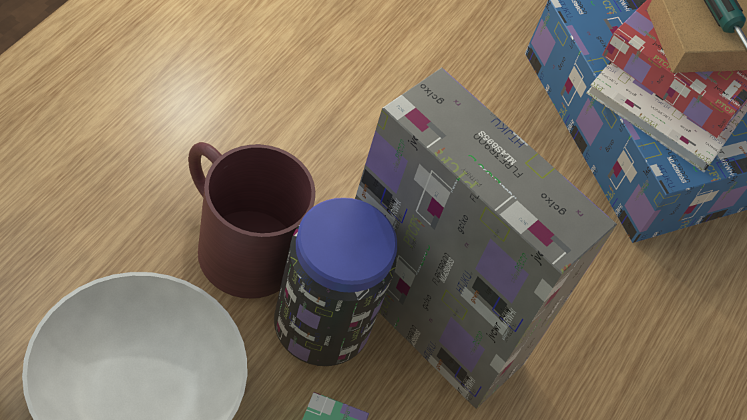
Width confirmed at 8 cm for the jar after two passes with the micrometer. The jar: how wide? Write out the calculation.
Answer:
Physical size = 8.0 cm (your figure)
There's nothing to calculate: the width is 8.0 cm.
